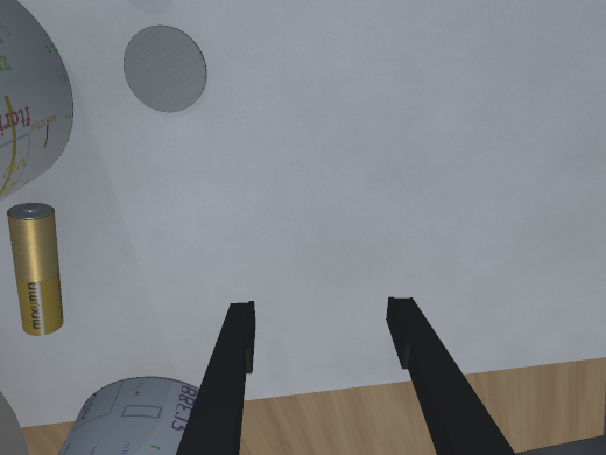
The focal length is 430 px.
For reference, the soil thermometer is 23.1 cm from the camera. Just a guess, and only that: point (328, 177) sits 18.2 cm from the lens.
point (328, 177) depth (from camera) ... 15.3 cm
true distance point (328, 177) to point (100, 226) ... 8.6 cm
